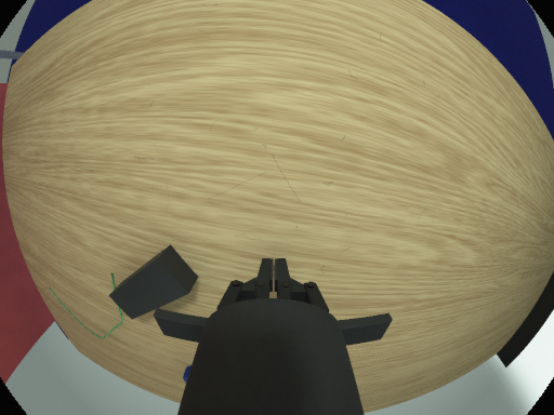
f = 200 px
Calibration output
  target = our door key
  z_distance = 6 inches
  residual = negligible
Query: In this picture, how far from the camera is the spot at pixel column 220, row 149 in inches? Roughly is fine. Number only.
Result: 5
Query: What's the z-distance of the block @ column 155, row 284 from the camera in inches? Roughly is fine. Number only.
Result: 5
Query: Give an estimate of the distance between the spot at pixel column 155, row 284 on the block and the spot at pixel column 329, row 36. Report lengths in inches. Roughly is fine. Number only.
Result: 9
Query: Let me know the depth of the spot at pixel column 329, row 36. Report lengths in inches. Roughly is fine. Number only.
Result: 4
